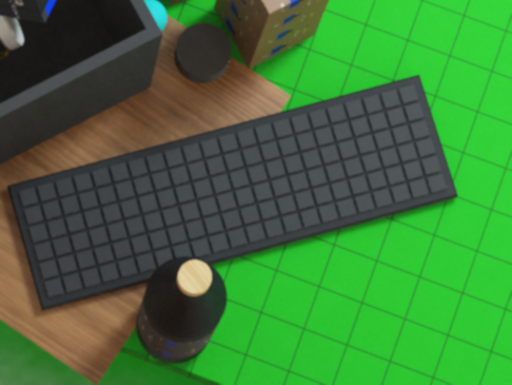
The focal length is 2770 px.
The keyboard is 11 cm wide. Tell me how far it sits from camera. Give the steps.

Real size = 11.0 cm (your figure)
Edge pixels: (215, 129), (249, 254)
Size in pixels = √((249 − 215)² + (254 − 129)²) = 130 px
Distance from the camera = focal length × real size / size in pixels = 2770 × 11.0 / 130 = 234.4 cm
